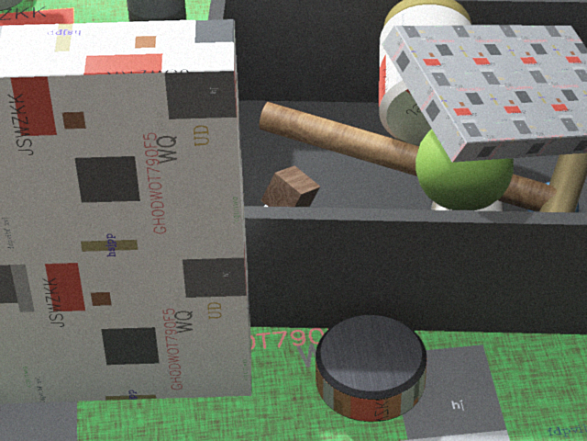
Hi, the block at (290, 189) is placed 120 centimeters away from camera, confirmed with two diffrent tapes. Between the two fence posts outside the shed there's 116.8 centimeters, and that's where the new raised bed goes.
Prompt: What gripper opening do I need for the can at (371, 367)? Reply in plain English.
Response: 8.5 centimeters

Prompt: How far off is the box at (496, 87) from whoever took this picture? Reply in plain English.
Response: Depth: 117.8 centimeters.

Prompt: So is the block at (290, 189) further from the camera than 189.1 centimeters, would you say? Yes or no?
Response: no

